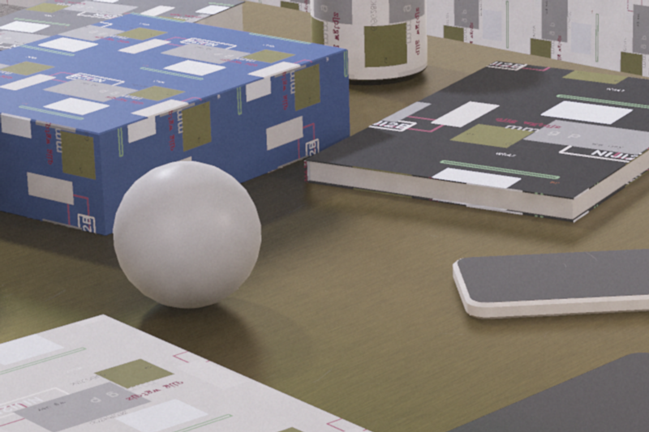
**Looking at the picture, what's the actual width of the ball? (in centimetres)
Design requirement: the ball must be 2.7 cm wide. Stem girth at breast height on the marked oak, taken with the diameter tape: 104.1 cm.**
6.8 cm

